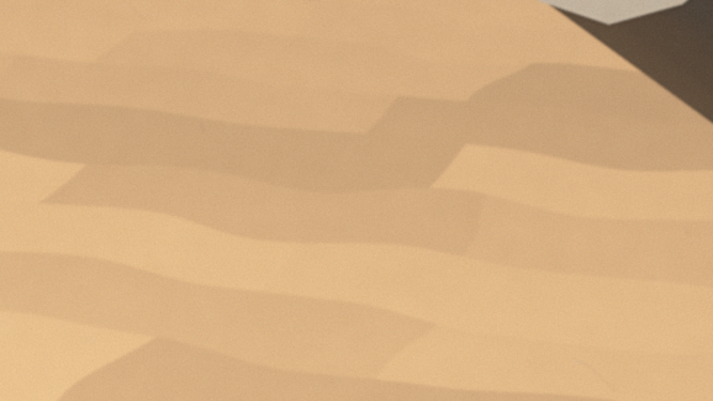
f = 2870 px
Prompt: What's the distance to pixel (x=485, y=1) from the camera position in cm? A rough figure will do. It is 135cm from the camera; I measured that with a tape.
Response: 135

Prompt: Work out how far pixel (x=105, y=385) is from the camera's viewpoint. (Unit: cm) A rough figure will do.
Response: 96

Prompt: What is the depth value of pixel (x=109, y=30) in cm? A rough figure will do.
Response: 132

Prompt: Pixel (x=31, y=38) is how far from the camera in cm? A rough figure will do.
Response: 131

